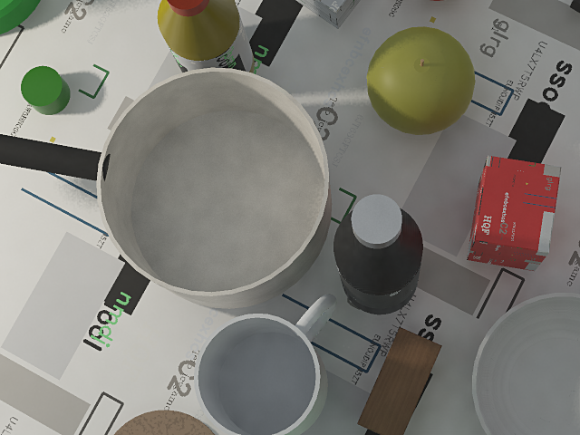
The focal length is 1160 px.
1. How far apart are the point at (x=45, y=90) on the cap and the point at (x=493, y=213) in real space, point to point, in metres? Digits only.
0.374
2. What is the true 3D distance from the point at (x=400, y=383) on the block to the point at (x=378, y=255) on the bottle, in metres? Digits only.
0.169
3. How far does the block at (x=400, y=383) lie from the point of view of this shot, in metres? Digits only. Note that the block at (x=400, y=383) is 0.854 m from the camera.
0.854
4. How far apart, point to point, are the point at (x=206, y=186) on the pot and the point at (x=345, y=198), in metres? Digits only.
0.113
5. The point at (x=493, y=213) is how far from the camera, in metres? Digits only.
0.827
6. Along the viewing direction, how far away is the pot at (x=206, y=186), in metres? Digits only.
0.933
